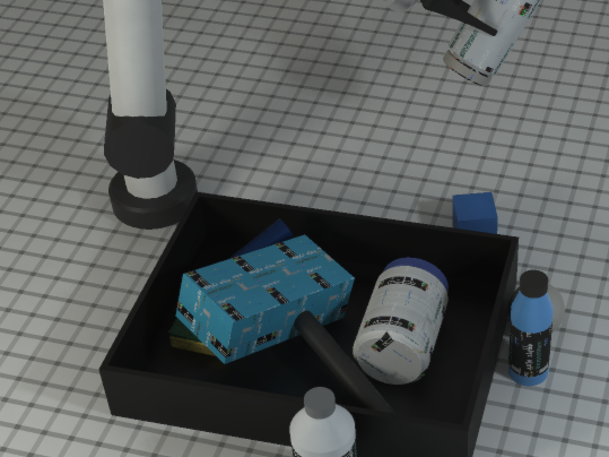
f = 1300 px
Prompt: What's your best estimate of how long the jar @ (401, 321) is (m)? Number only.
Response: 0.15

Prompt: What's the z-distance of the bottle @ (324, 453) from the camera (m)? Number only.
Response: 1.26

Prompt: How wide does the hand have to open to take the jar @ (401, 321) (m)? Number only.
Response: 0.08

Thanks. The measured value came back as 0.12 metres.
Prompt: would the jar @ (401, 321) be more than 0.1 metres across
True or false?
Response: True.

